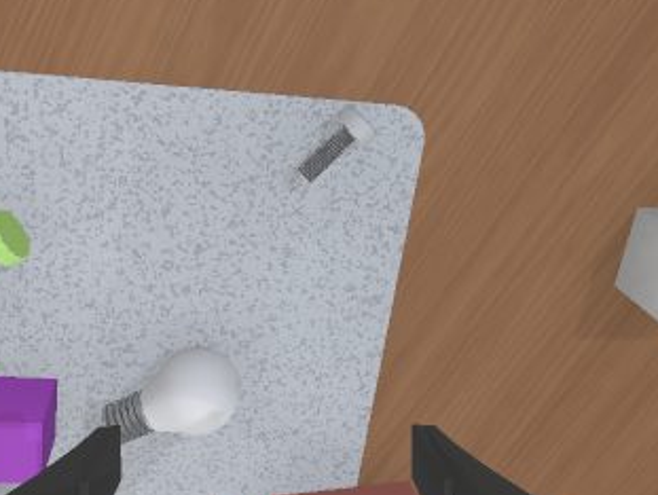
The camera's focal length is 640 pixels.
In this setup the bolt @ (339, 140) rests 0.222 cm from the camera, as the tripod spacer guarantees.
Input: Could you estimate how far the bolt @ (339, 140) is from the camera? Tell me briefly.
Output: About 0.222 metres, going by the photo. Is 0.222 cm a typo?
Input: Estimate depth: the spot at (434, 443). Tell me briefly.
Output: Estimated at 0.134 metres.
